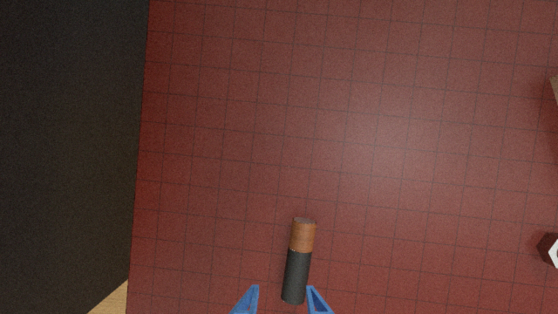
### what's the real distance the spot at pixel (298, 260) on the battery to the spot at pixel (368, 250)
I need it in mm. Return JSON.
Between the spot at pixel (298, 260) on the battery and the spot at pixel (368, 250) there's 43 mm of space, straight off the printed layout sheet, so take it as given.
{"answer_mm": 43}

